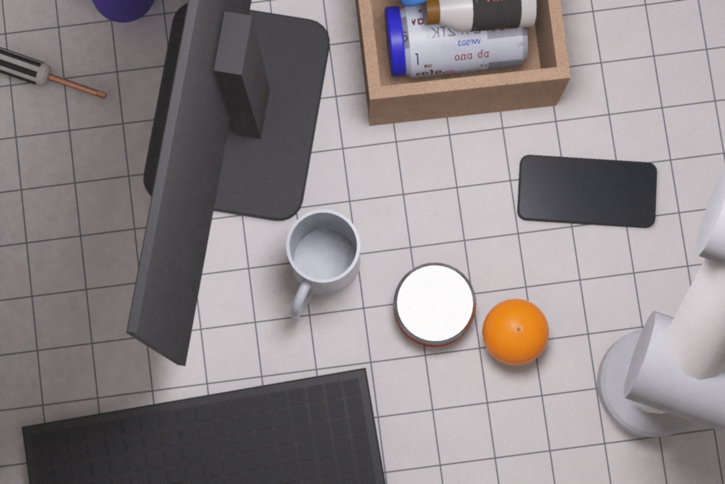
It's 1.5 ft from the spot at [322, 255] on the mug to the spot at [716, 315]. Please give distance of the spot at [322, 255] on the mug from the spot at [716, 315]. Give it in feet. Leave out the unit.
1.5
